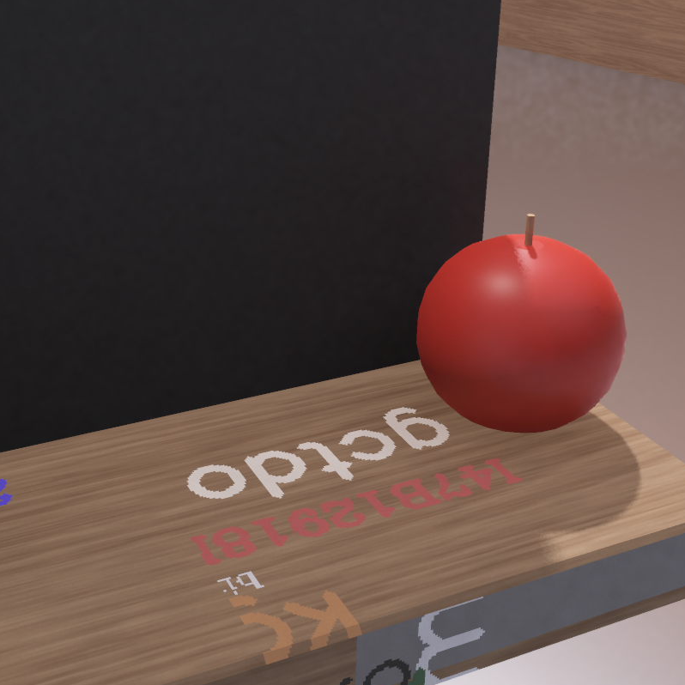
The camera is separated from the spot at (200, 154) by 14.4 inches.
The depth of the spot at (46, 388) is 14.7 inches.
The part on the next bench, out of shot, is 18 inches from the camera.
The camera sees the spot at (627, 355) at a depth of 71.6 inches.
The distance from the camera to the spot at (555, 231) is 91 inches.
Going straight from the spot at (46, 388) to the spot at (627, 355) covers 60.7 inches.
